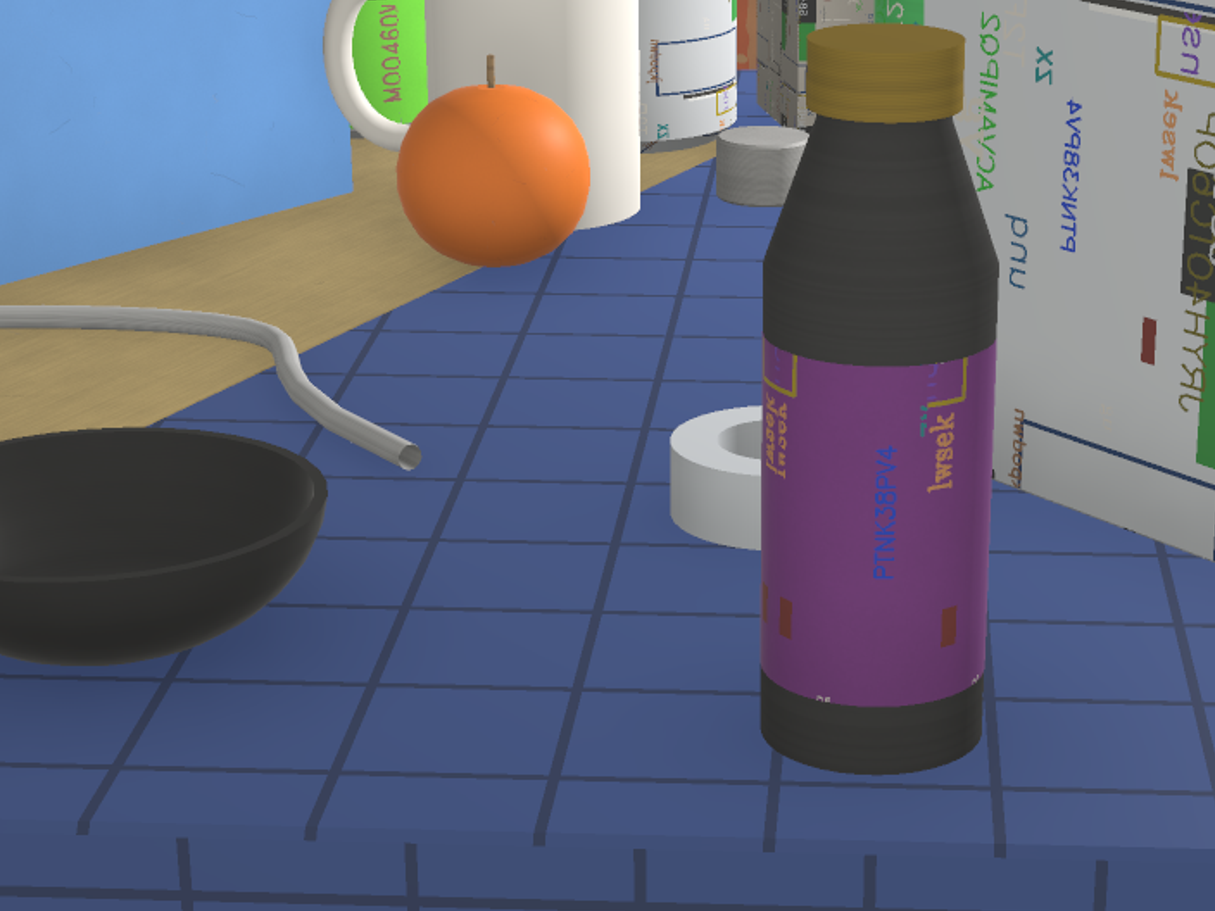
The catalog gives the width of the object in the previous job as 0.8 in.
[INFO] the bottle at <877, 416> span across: 1.8 in
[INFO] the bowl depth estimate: 26.4 in
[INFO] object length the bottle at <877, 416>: 5.8 in
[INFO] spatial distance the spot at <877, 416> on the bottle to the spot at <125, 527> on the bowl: 8.4 in
